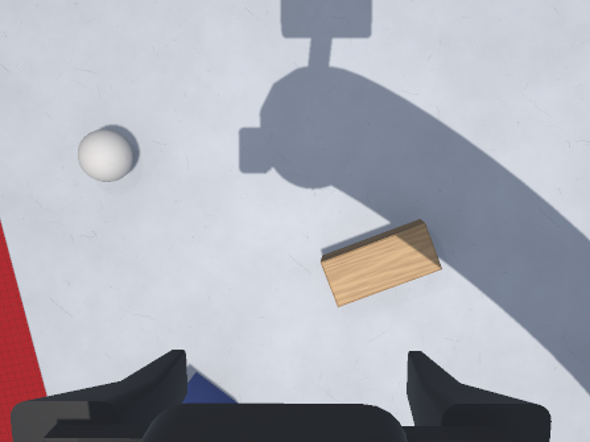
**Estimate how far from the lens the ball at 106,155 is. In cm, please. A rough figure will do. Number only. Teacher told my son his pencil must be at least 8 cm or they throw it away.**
44

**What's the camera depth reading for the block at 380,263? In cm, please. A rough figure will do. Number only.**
43

